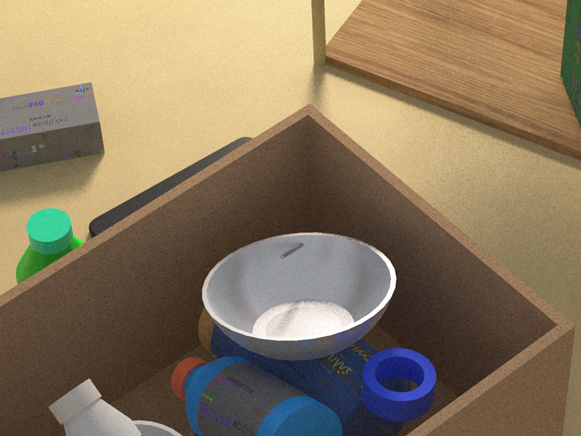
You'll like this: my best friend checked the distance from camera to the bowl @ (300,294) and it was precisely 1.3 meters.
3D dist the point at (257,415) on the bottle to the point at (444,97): 0.4 meters.
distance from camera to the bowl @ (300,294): 1.3 meters.
